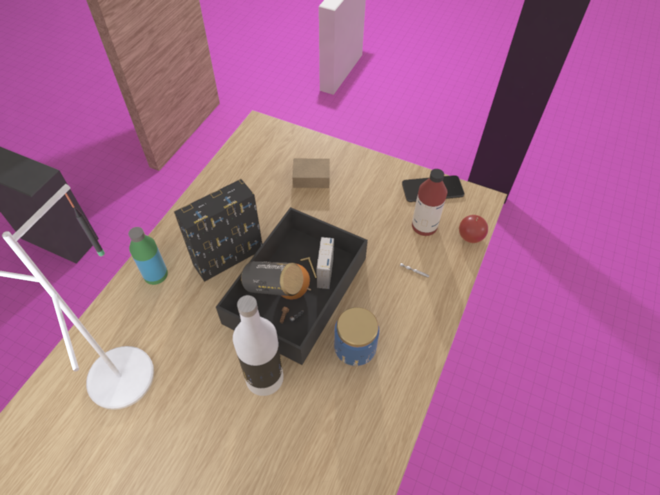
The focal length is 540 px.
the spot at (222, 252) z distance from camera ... 1182 mm.
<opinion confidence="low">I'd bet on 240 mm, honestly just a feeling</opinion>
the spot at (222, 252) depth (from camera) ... 1182 mm.
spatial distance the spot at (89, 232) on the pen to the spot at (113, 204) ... 1745 mm.
